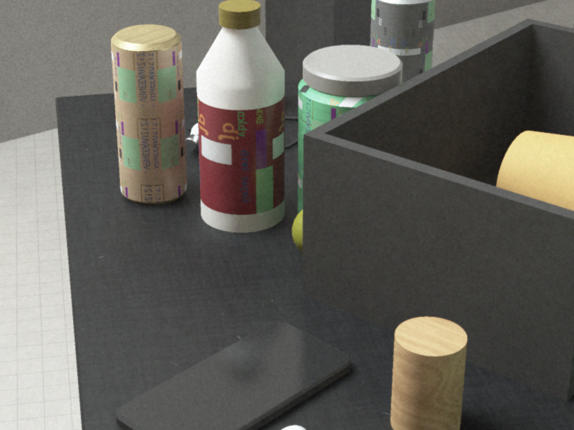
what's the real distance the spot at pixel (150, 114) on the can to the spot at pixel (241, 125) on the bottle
roughly 0.082 meters

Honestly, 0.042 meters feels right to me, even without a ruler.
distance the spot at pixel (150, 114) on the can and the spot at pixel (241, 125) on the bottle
roughly 0.082 meters

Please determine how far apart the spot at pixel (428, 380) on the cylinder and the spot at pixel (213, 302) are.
roughly 0.204 meters

